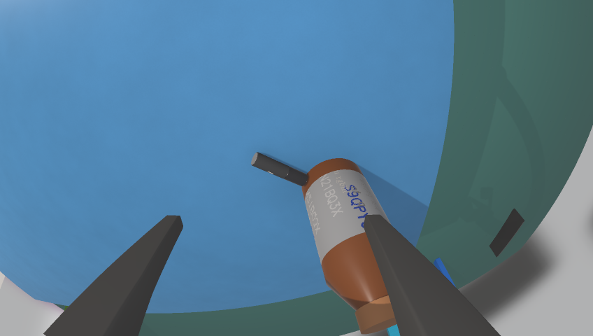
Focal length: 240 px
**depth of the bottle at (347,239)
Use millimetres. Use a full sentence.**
Seen from the camera, the bottle at (347,239) lies at a depth of 128 mm.

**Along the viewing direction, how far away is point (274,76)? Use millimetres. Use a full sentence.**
The depth at point (274,76) is 139 mm.

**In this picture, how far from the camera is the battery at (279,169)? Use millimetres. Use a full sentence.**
The z-distance from the camera to the battery at (279,169) is 170 mm.

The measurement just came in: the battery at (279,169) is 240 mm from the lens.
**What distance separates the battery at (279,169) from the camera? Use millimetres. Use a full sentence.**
Relative to the camera, the battery at (279,169) sits at a depth of 240 mm.

